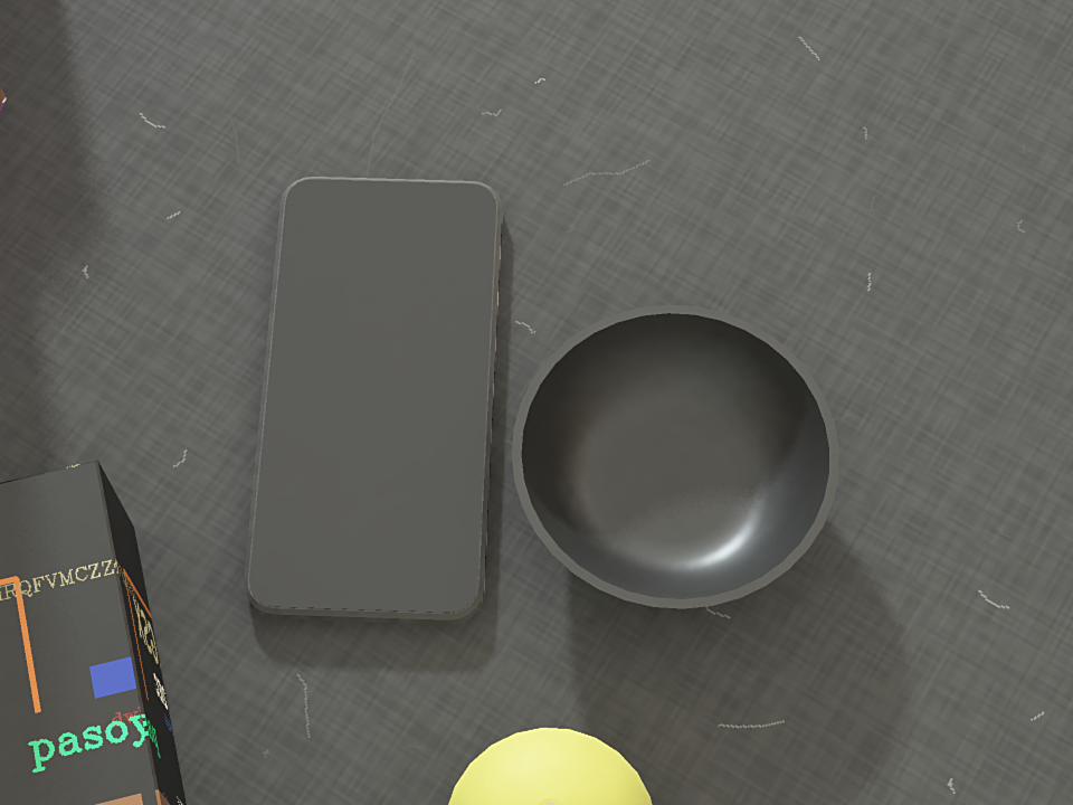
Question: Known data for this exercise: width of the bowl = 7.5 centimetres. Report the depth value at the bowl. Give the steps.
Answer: True size = 7.5 cm (from the question)
Edges: (512, 457), (838, 457)
Size in pixels = 838 - 512 = 326 px
Focal length ≈ 2060 px
Distance = focal length · true size / size in pixels = 2060 · 7.5 / 326 = 47.4 cm
